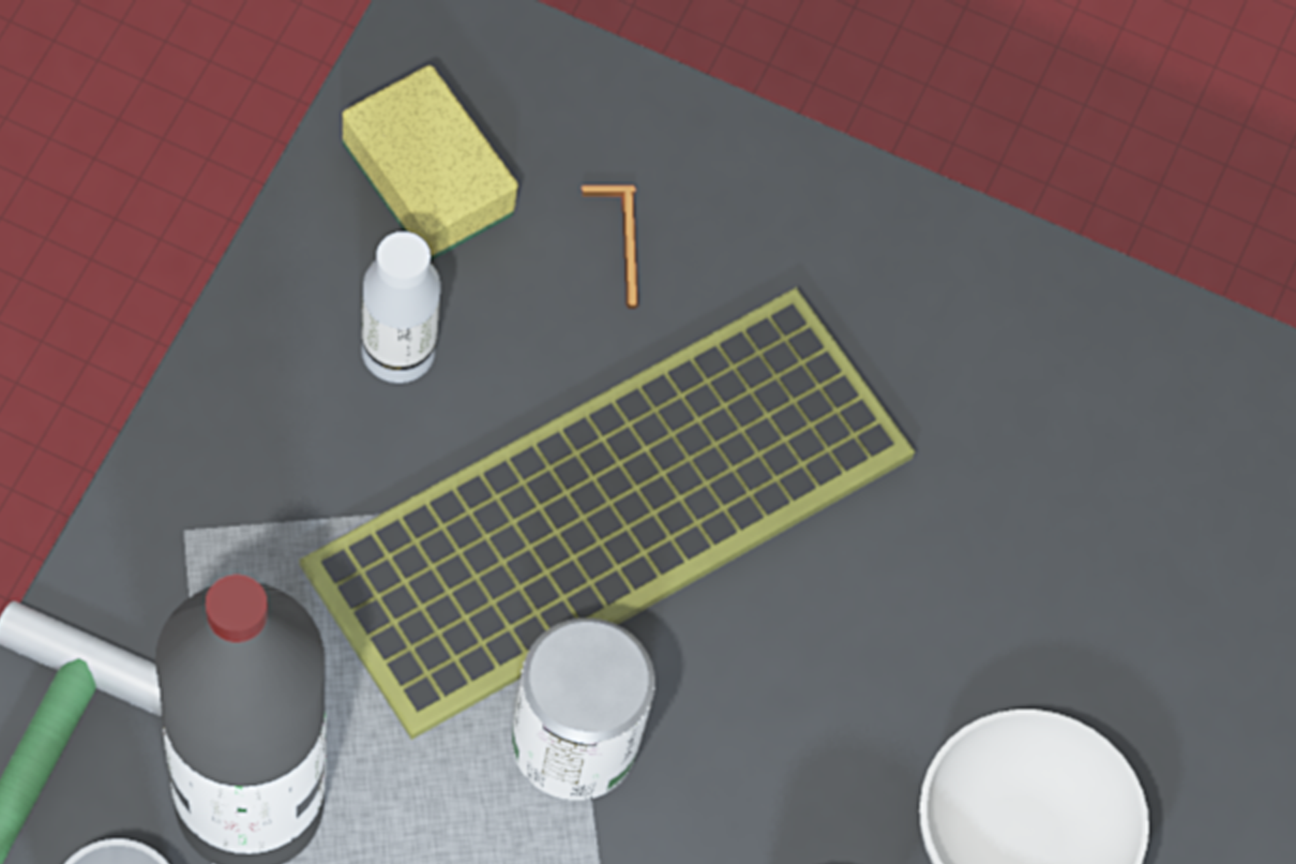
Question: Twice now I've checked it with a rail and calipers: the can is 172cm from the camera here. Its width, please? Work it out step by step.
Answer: Distance ≈ 172.0 cm (given)
Edge pixels: (517, 696), (644, 721)
Span in the image = sqrt((644 - 517)^2 + (721 - 696)^2) = 129 px
Focal length ≈ 3100 px
Actual span = distance * span in the image / focal length = 172.0 * 129 / 3100 = 7.2 cm
